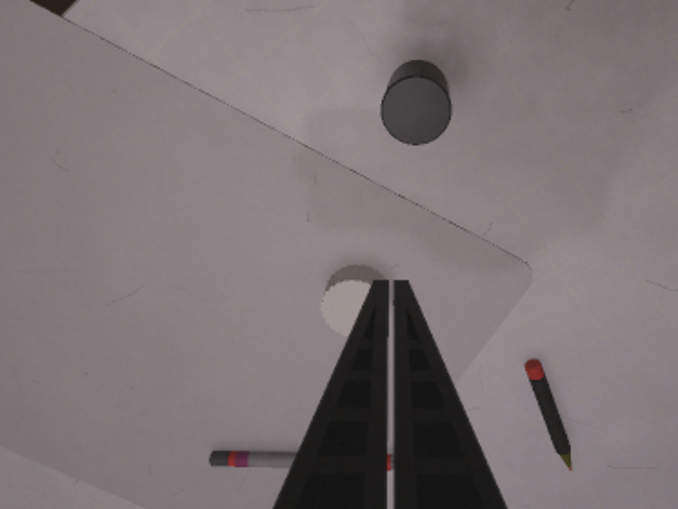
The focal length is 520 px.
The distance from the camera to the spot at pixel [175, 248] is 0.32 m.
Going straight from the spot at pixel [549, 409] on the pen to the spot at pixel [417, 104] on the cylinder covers 0.22 m.
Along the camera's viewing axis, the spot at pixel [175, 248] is 0.32 m out.
